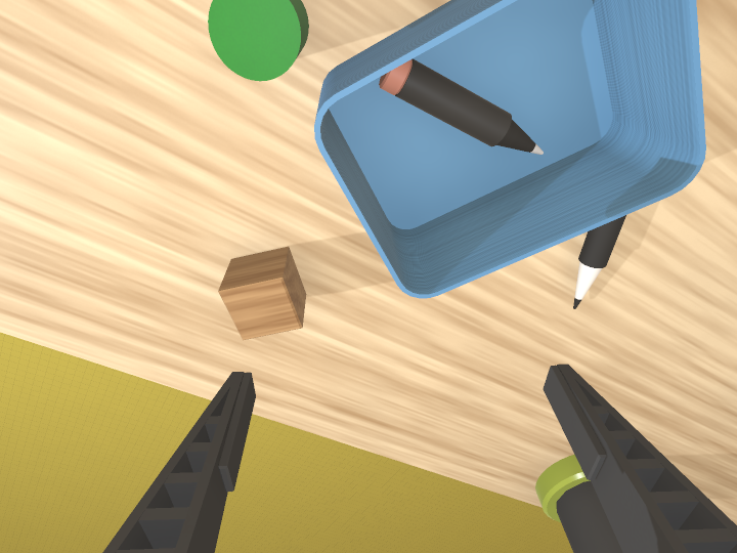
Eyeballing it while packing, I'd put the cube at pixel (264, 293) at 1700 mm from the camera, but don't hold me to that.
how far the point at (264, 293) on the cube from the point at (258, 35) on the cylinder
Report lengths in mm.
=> 124
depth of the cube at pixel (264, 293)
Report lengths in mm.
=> 235
